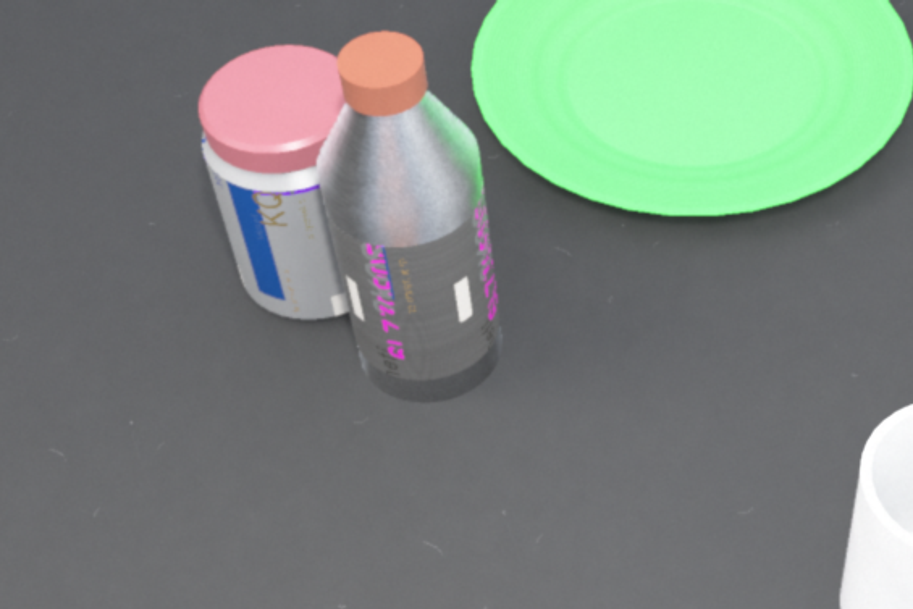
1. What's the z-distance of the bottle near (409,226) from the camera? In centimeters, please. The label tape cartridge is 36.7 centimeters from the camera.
58.5 centimeters
